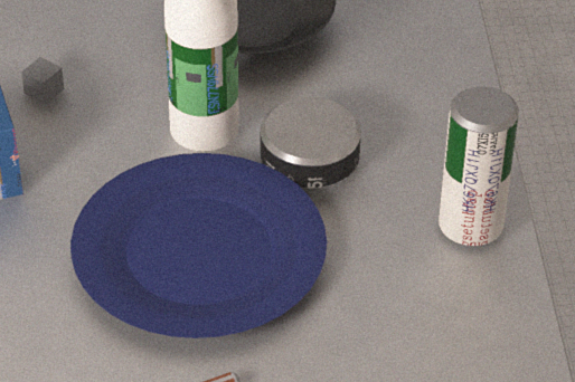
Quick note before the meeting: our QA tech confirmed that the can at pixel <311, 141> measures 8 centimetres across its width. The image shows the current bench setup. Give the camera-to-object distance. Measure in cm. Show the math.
Physical size ≈ 8.0 cm, as given
Edges: (261, 142), (359, 142)
Size in the image = 359 - 261 = 98 px
Focal length ≈ 1840 px
Depth = focal length × physical size / size in the image = 1840 × 8.0 / 98 = 150.2 cm
